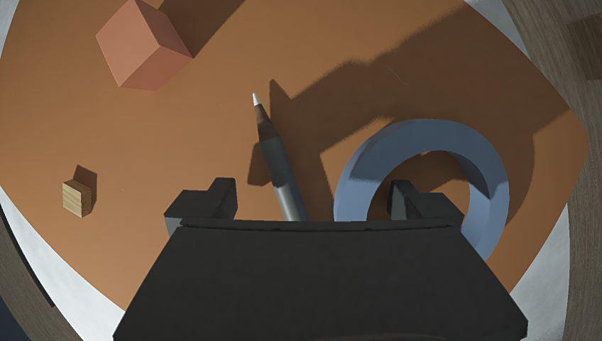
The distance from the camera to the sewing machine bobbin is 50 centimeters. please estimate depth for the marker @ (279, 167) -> approx. 14.1 centimeters
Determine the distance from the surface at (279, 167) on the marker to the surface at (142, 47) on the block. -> approx. 9.5 centimeters
